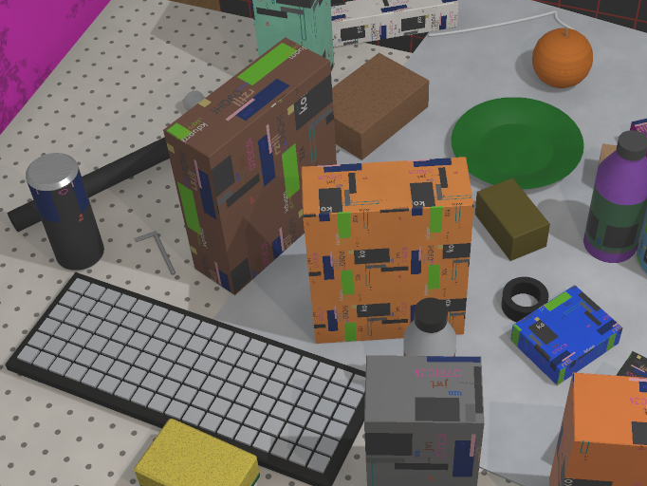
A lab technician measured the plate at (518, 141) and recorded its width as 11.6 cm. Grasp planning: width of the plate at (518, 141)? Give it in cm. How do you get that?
True span ≈ 11.6 cm (given)
No estimate is needed, so the answer is 11.6 cm.
